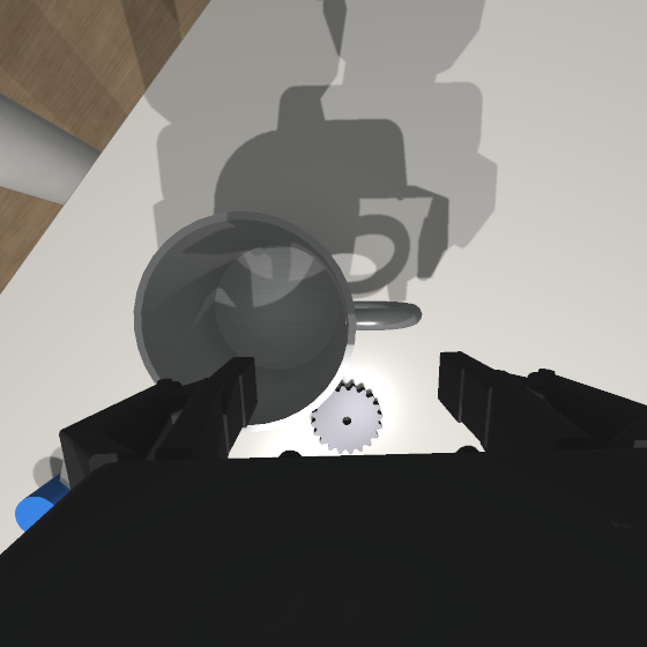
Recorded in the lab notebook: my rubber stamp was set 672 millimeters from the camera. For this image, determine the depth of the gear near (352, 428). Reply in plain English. The z-distance from the camera to the gear near (352, 428) is 213 millimeters.
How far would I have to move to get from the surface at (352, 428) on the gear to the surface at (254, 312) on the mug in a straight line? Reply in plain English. A straight line from the surface at (352, 428) on the gear to the surface at (254, 312) on the mug would be 104 millimeters long.
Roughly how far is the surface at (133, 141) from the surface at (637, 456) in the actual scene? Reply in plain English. The 3D distance between the surface at (133, 141) and the surface at (637, 456) comes to 264 millimeters.
